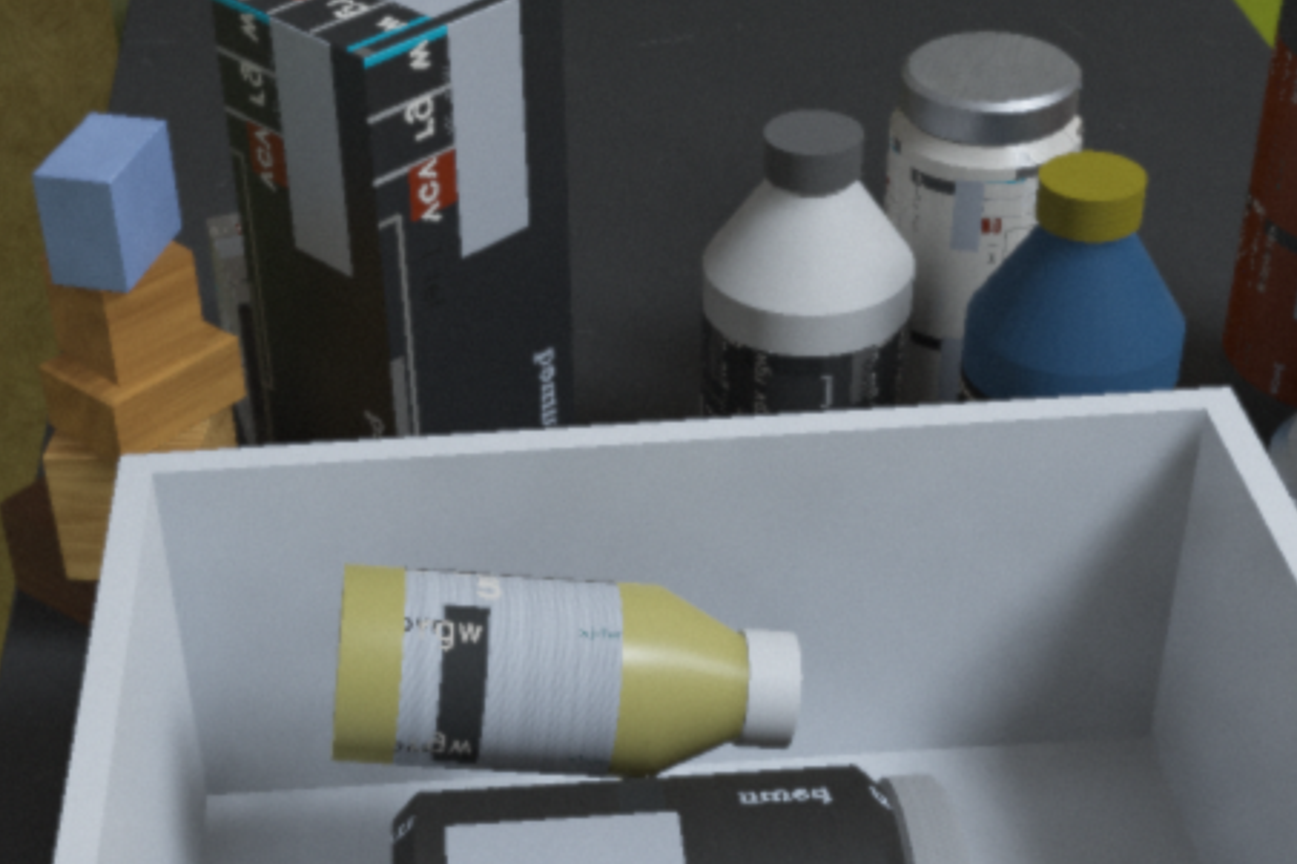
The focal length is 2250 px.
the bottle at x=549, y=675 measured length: 11.5 cm.
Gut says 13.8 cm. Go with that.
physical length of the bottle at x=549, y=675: 11.5 cm.
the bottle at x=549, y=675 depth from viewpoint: 54.3 cm.
